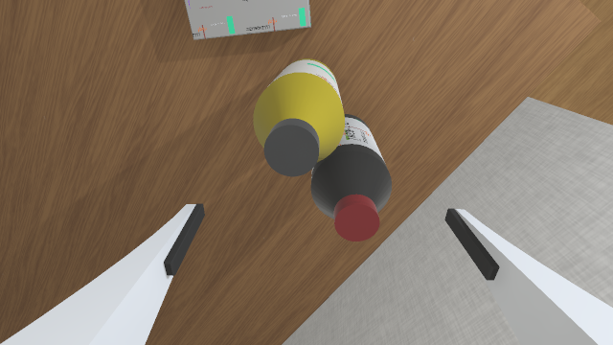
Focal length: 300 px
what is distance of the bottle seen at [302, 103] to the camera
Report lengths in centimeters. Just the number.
18.3
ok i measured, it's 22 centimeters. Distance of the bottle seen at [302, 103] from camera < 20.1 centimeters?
No
